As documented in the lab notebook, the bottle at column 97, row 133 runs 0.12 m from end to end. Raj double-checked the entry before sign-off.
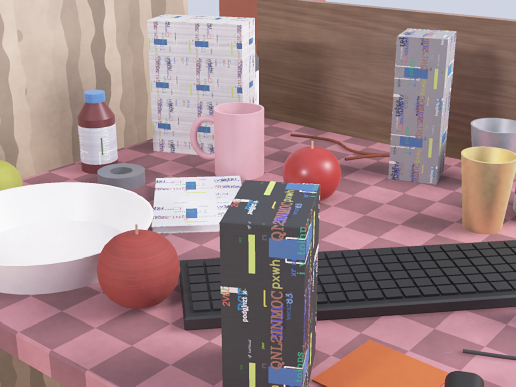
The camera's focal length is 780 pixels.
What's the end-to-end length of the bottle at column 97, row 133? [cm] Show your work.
Physical size ≈ 12.0 cm (your figure)
So the length is 12.0 cm.
